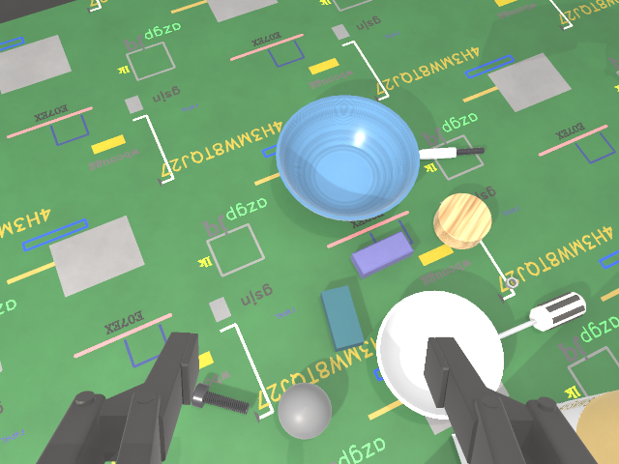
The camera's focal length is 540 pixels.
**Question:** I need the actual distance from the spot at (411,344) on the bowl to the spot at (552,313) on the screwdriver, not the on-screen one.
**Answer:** 12.4 cm.

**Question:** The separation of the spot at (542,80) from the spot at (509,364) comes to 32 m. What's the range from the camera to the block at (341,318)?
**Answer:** 46.8 cm.

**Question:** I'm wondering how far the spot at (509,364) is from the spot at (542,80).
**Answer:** I think there's been a mix-up: it looks like 31.6 cm, not 32 m.

